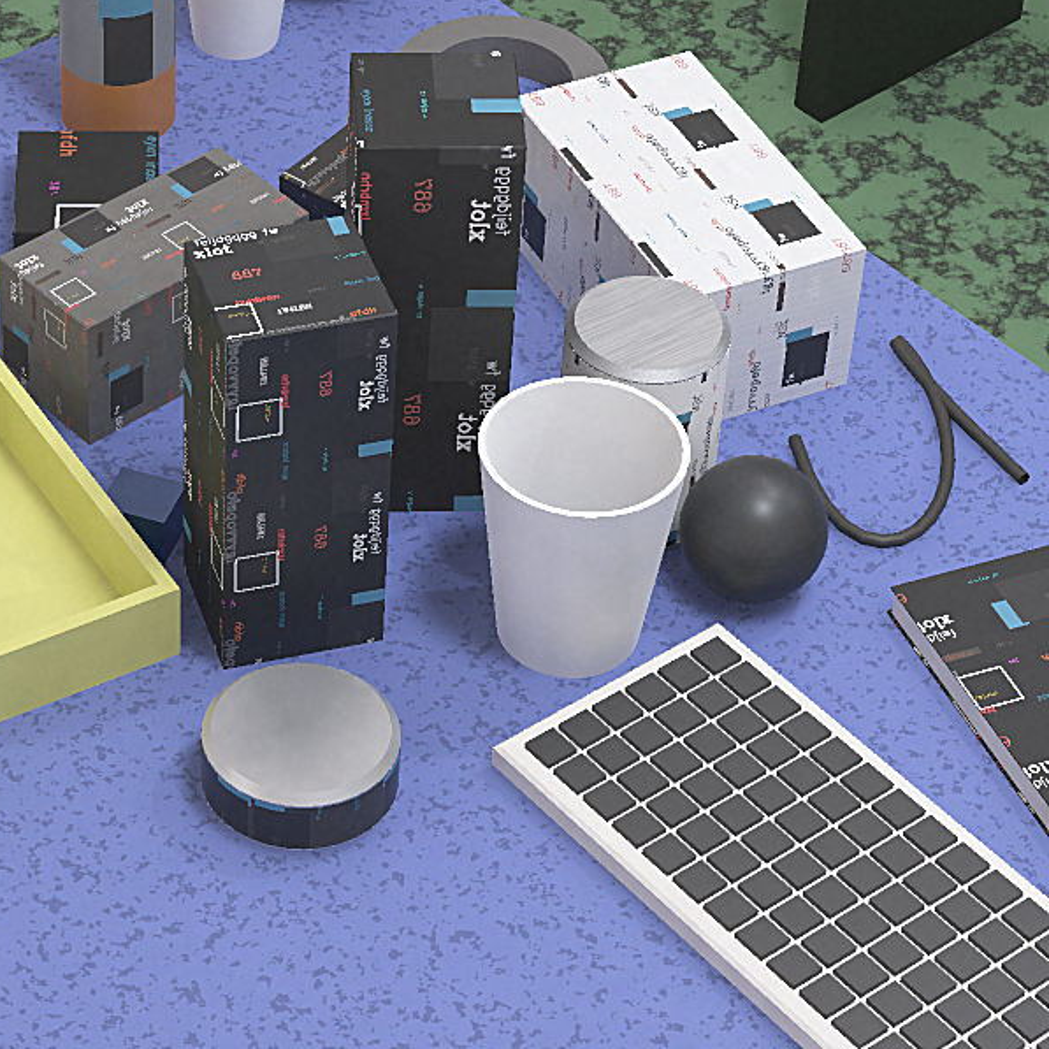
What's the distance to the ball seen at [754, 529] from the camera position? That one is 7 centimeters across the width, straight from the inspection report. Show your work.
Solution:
Actual size = 7.0 cm, as given
Endpoints: (701, 477), (805, 581)
Apparent size = sqrt((805 - 701)^2 + (581 - 477)^2) = 147 px
Focal length ≈ 3930 px
Distance = focal length * actual size / apparent size = 3930 * 7.0 / 147 = 187.1 cm
